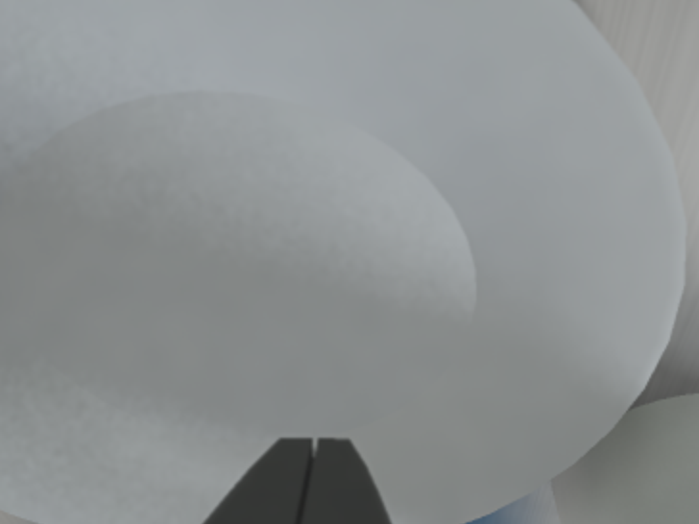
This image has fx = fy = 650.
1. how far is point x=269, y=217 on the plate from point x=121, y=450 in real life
87 millimetres.
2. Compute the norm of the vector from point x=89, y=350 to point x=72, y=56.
76 millimetres.
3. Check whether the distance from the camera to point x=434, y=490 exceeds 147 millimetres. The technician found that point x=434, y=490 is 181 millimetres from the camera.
Yes.
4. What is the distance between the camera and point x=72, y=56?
109 millimetres.
